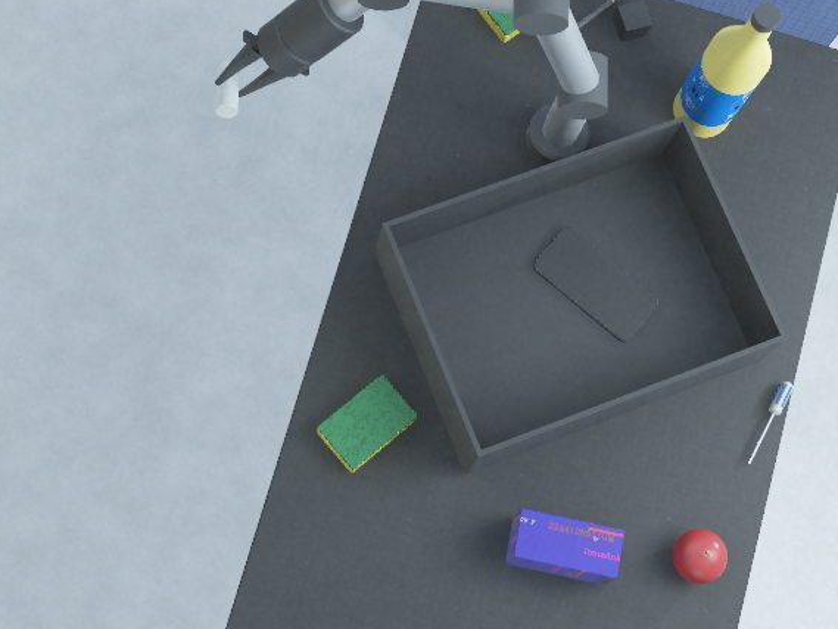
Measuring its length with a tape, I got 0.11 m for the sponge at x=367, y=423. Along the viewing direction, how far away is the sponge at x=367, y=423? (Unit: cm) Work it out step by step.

Real size = 11.0 cm (from the question)
Edges: (333, 451), (399, 396)
Size in the image = sqrt((399 - 333)**2 + (451 - 396)**2) = 86 px
Focal length ~ 1830 px
Distance = focal length * real size / size in the image = 1830 * 11.0 / 86 = 234.1 cm
